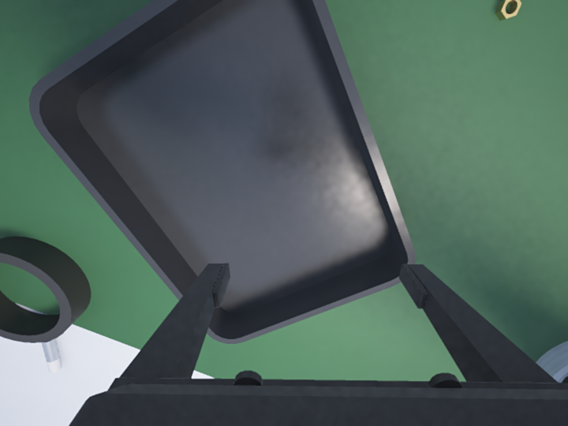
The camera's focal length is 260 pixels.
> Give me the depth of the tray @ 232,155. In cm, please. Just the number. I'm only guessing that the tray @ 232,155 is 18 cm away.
18.6
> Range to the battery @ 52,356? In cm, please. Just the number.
25.9
